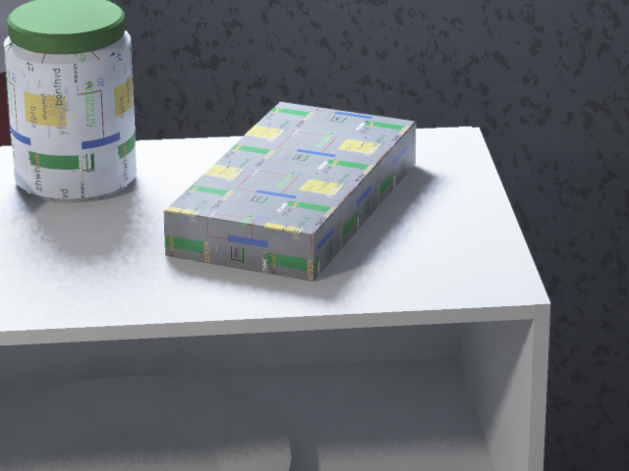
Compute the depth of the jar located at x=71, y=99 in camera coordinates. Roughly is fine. 150 cm
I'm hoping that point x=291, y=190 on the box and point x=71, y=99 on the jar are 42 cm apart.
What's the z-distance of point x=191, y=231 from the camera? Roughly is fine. 144 cm
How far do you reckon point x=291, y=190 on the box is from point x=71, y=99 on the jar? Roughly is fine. 17 cm
